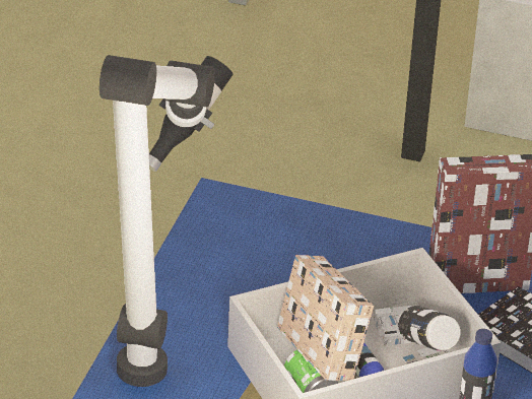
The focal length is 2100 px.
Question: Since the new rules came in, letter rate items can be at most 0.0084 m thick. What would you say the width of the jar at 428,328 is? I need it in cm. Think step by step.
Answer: Depth: about 380.4 cm
Edges: (423, 345), (435, 311)
Span in pixels = sqrt((435 - 423)^2 + (345 - 311)^2) = 36 px
Real span = depth * span in pixels / focal length = 380.4 * 36 / 2100 = 6.5 cm
